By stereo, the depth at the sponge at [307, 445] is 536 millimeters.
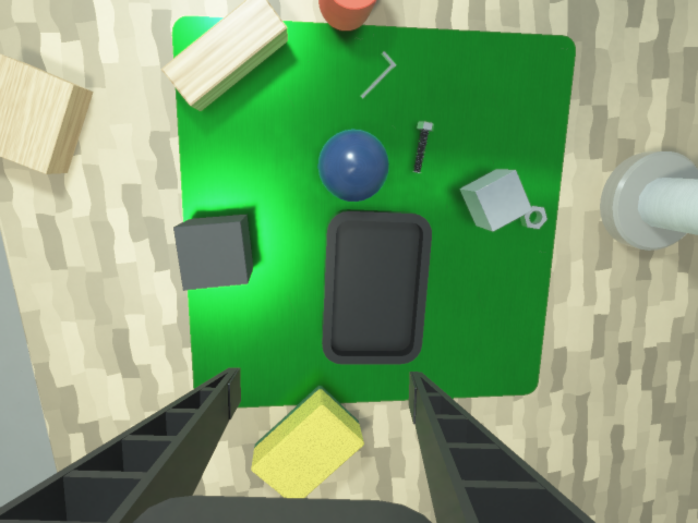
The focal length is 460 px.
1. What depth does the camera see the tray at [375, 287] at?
Approximately 554 millimeters
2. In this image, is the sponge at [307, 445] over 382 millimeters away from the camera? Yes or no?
Yes
